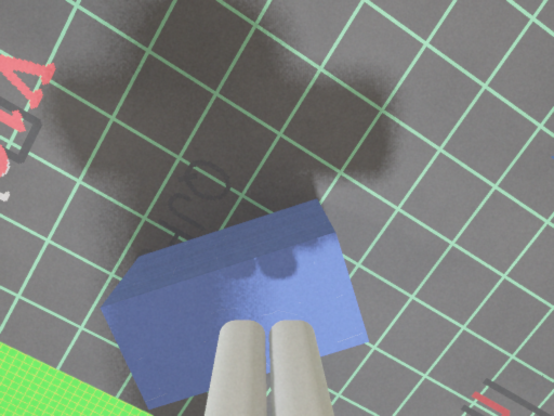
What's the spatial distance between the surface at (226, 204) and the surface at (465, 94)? 12.2 centimeters.
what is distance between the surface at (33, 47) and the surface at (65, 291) 11.5 centimeters.
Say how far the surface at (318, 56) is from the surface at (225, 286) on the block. 10.8 centimeters.
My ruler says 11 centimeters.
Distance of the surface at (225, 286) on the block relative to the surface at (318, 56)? 11 centimeters.
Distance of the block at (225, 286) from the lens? 16.4 centimeters.
